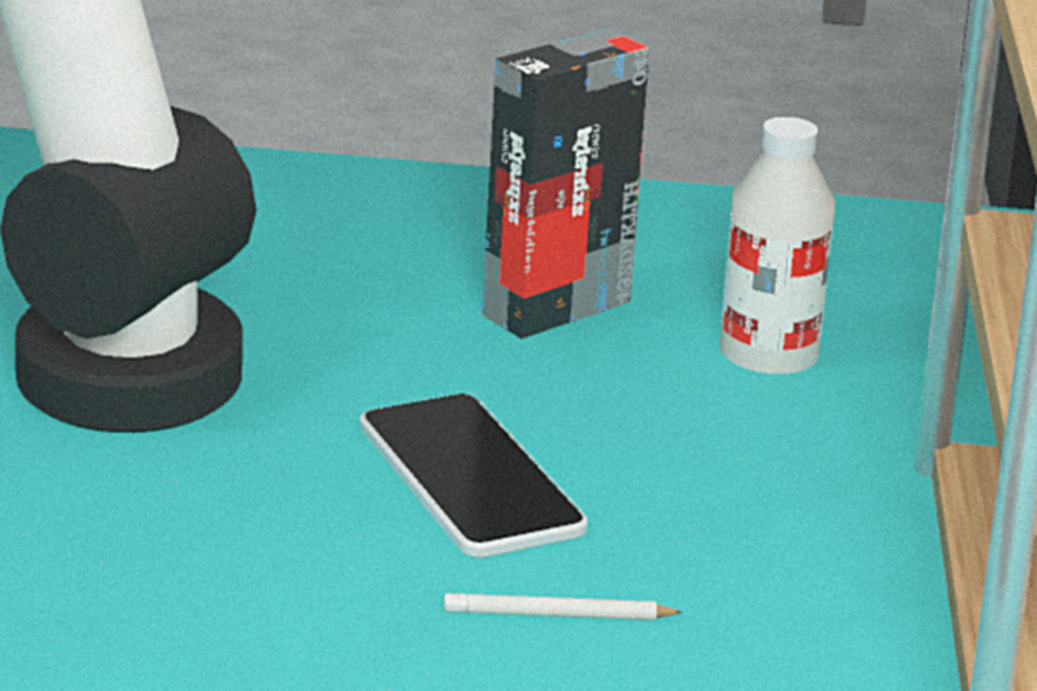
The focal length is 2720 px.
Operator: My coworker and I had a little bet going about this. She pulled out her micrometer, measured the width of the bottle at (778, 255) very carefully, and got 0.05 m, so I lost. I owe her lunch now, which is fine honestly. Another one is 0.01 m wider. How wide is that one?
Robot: 0.06 m
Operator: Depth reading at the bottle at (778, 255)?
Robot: 1.36 m
